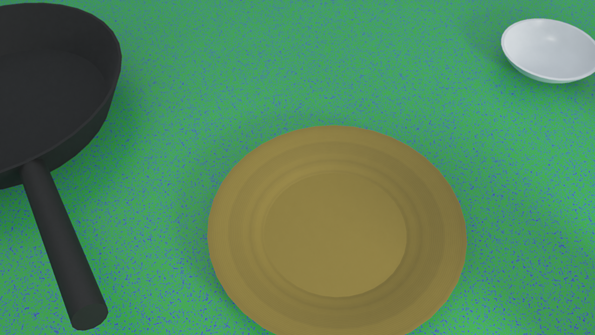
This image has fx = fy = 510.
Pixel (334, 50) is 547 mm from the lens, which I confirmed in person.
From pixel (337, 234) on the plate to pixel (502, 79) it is 249 mm.
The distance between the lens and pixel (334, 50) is 547 mm.
